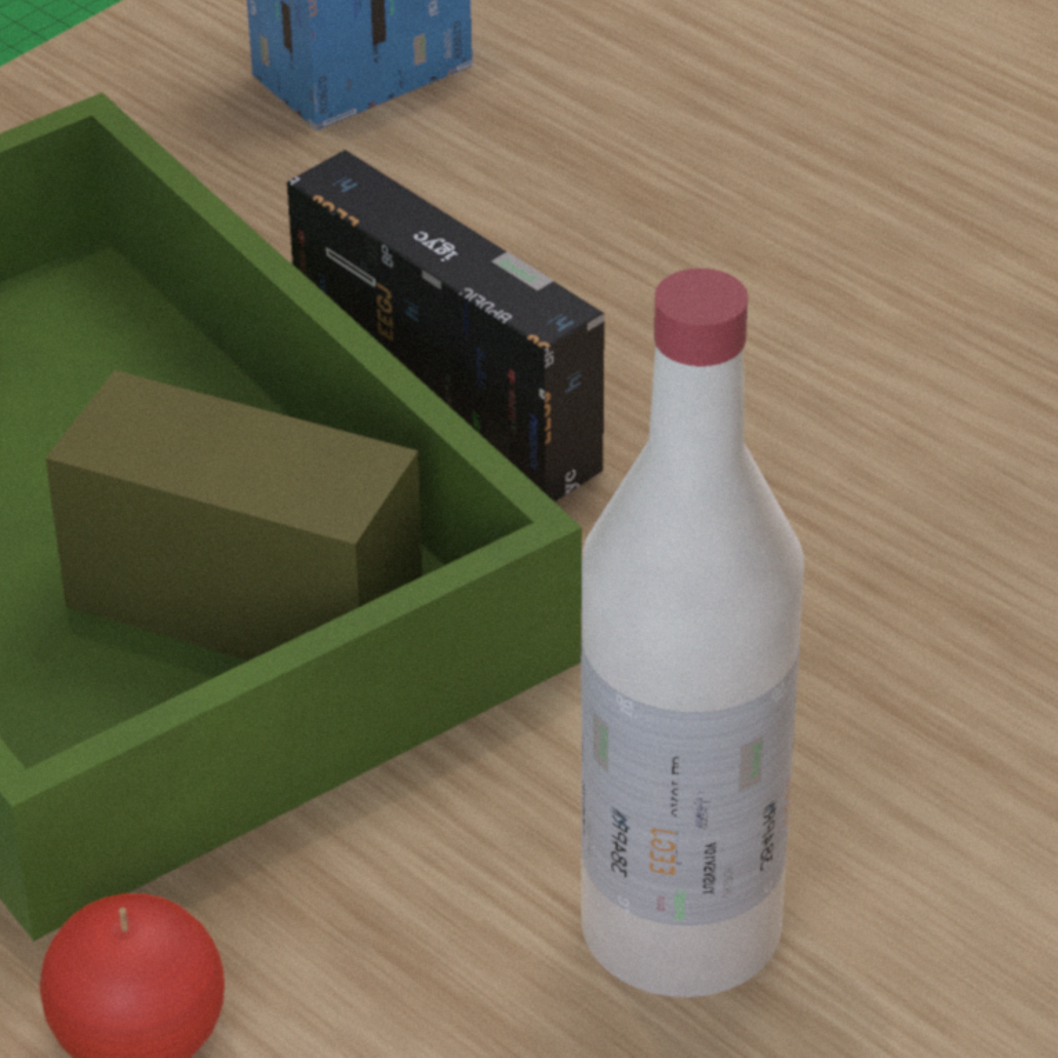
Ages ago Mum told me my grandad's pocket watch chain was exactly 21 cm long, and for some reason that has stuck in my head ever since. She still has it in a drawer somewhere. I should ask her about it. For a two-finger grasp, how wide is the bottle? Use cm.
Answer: 7.4 cm.
